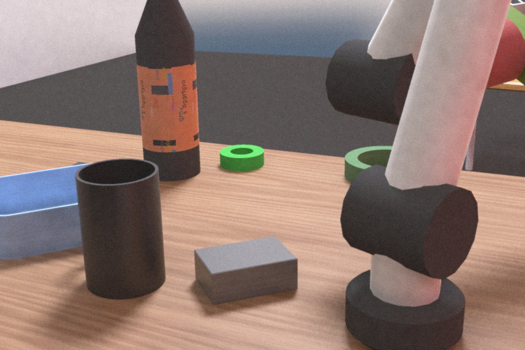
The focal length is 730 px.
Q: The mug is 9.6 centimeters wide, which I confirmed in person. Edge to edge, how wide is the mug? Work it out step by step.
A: Physical size = 9.6 cm (given)
Answer: 9.6 cm
